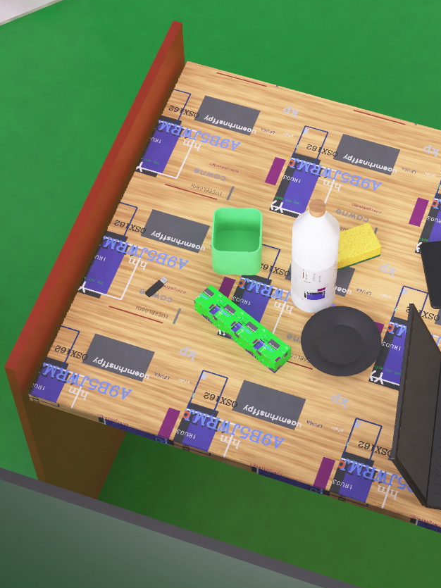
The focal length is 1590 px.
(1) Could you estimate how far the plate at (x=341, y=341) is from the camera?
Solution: Roughly 3.09 m
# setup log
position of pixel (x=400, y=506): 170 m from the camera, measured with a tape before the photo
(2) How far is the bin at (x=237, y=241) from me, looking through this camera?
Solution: Roughly 3.21 m
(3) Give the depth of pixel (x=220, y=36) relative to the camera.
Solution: Roughly 4.61 m
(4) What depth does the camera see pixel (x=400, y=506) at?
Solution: I think there's been a mix-up: it looks like 2.92 m, not 170 m.
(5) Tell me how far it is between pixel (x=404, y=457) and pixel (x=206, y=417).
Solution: Roughly 0.42 m
